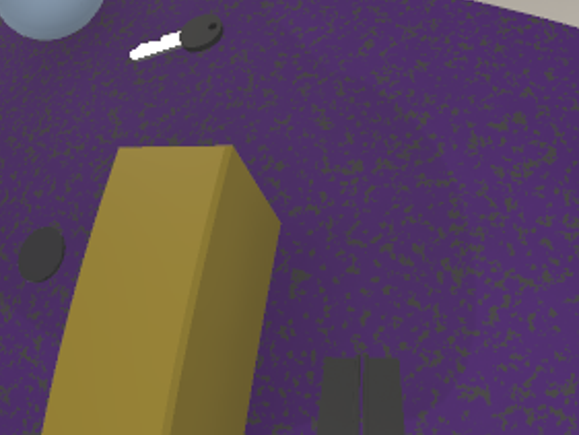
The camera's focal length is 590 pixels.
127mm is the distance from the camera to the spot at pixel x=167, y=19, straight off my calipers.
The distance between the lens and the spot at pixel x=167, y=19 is 127mm.
